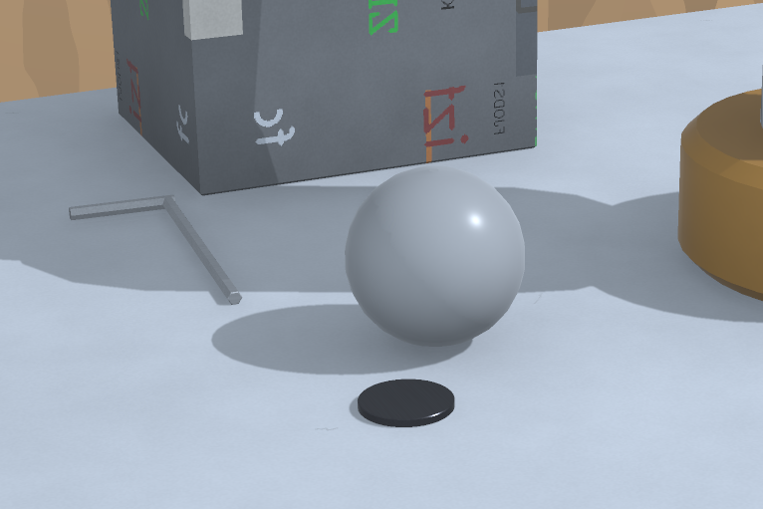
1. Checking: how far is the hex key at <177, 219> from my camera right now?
55 cm
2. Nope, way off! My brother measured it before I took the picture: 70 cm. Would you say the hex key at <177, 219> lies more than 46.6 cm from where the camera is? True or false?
true
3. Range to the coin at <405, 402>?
55.8 cm
